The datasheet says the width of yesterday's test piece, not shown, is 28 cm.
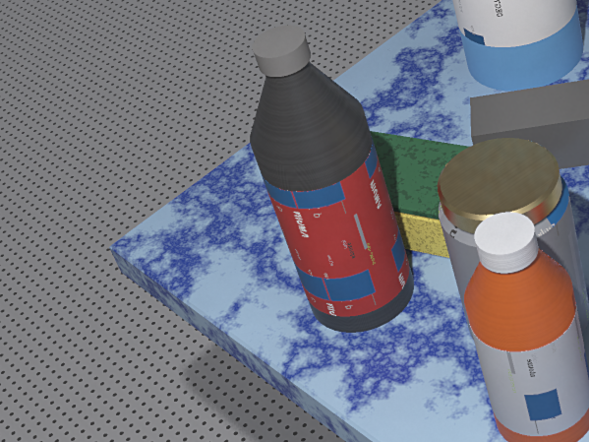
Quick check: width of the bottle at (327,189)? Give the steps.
Distance from the camera ≈ 76.6 cm
Edge pixels: (270, 196), (378, 160)
Size in pixels = √((378 - 270)² + (196 - 160)²) = 114 px
Focal length ≈ 1330 px
True size = distance from the camera · size in pixels / focal length = 76.6 · 114 / 1330 = 6.6 cm
